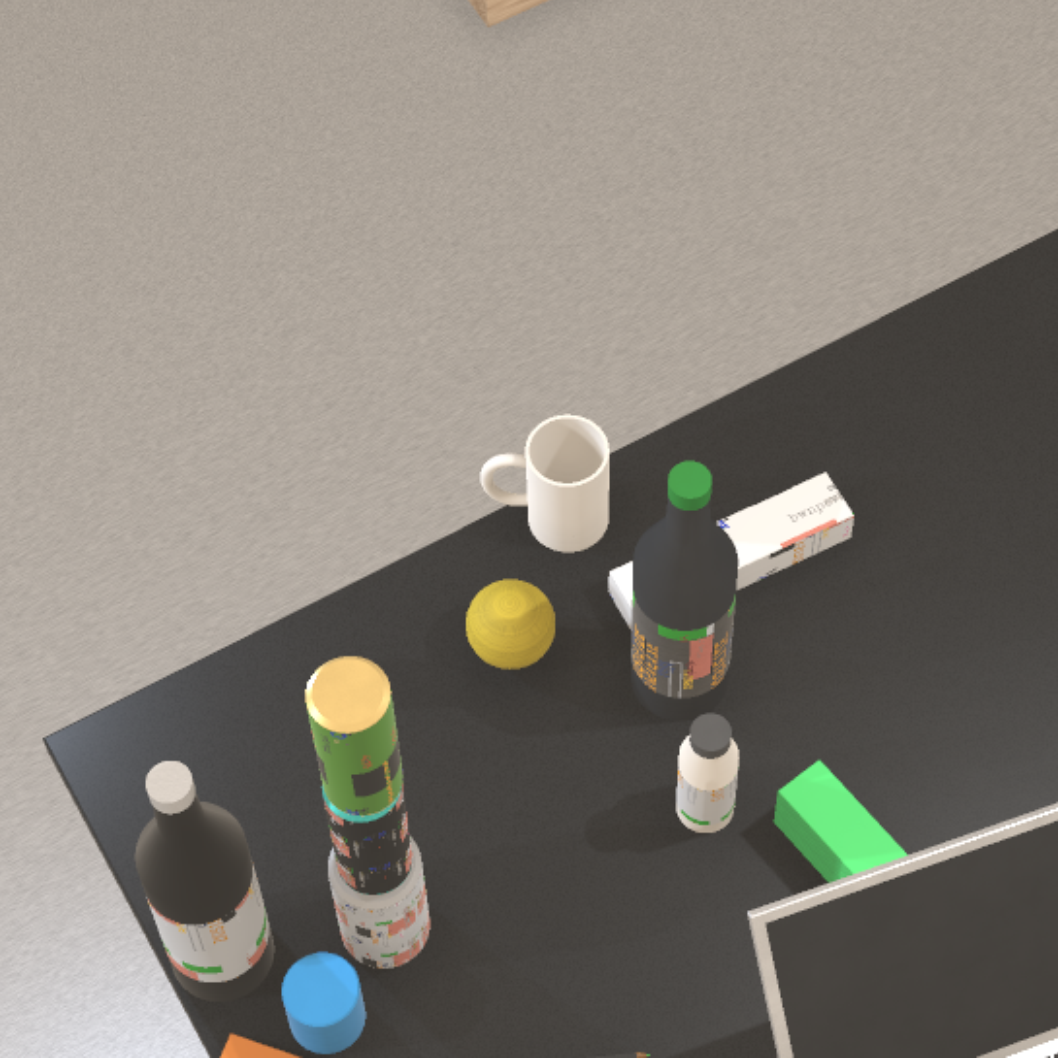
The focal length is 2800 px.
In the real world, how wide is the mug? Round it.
9 cm

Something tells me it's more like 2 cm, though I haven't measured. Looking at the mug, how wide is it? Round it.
9 cm

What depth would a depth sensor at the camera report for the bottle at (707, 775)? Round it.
203 cm

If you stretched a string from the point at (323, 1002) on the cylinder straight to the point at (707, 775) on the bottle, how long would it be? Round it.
32 cm

